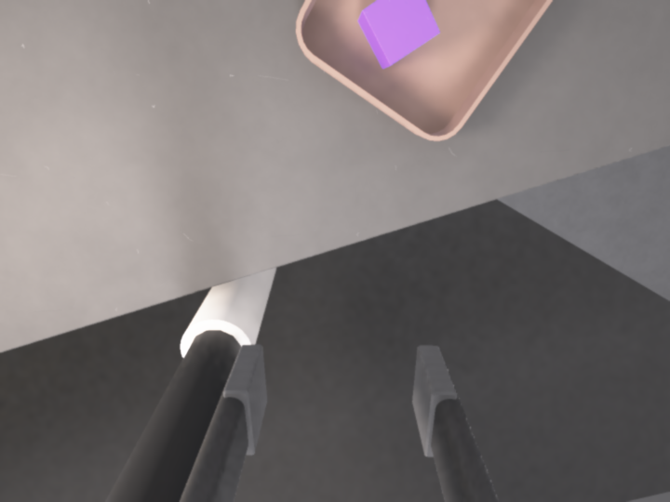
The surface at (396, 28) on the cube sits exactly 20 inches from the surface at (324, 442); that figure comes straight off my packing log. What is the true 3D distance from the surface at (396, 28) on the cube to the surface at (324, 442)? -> 20 inches.
